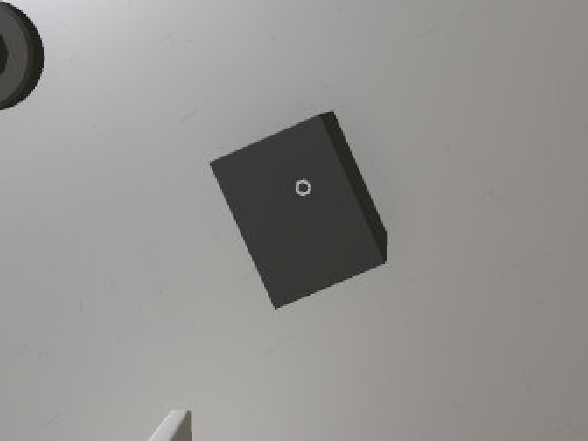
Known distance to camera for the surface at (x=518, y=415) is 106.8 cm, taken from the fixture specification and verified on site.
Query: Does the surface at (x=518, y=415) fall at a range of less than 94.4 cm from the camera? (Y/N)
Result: N
